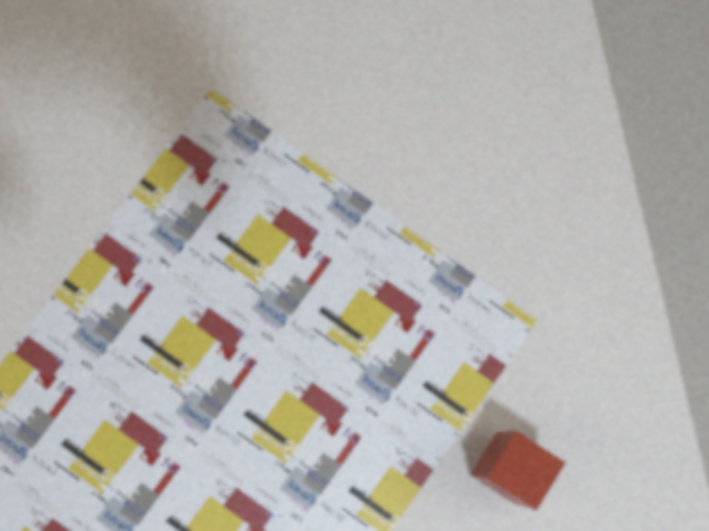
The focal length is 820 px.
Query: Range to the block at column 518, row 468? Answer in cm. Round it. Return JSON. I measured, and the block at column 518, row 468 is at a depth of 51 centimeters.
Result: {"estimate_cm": 51}
